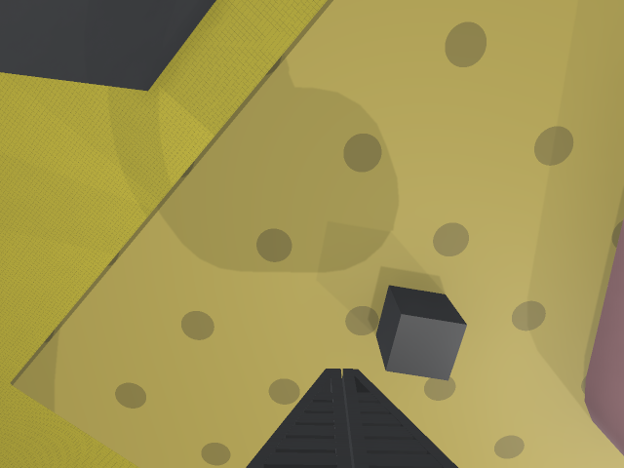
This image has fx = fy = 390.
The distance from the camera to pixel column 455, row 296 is 0.179 metres.
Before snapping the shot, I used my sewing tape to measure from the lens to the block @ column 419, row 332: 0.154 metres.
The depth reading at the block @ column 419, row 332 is 0.154 metres.
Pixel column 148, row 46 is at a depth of 0.685 metres.
